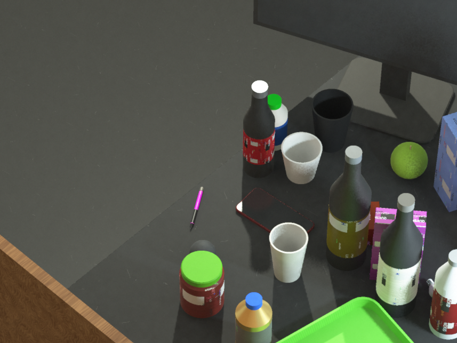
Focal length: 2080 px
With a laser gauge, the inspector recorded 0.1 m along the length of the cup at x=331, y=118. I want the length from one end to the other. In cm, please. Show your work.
Actual size: about 10.0 cm (your figure)
So the length is 10.0 cm.
